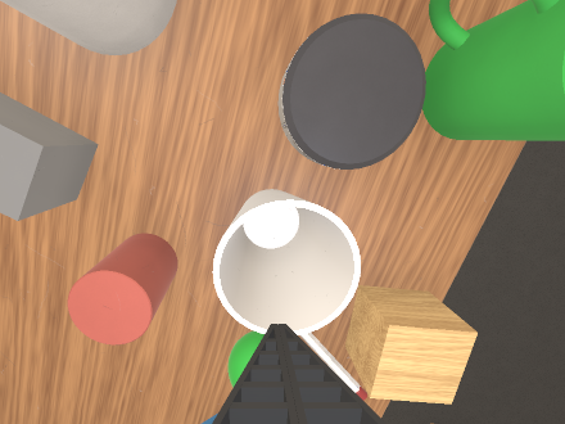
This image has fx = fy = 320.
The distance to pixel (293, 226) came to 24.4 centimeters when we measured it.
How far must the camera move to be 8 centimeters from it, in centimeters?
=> 16.4 centimeters
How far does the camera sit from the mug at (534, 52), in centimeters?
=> Approximately 15.1 centimeters
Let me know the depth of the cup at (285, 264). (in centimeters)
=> Approximately 22 centimeters
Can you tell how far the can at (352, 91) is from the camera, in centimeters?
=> Approximately 19.8 centimeters
